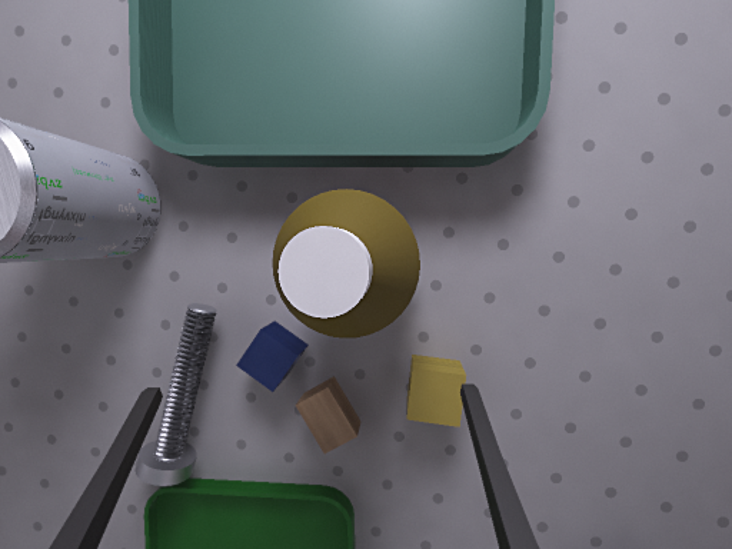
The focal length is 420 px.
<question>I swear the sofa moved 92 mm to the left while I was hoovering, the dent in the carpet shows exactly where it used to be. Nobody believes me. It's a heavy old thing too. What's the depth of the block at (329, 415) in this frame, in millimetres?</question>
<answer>Approximately 280 mm.</answer>
